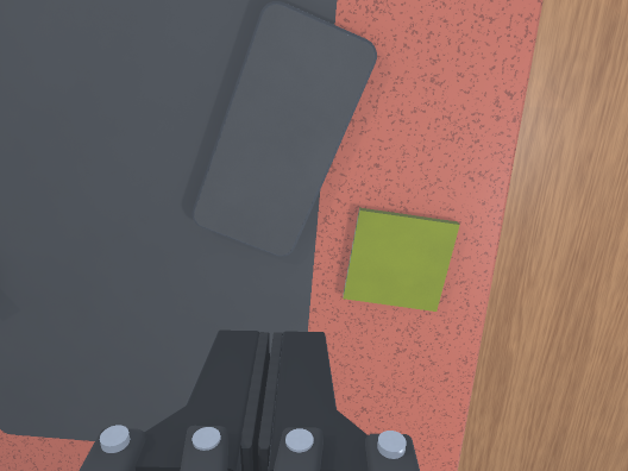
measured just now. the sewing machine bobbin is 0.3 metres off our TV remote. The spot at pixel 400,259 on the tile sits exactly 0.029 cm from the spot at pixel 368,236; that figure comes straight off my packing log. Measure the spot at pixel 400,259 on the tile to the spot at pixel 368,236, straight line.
About 0.029 metres, going by the photo. Is 0.029 cm a typo?
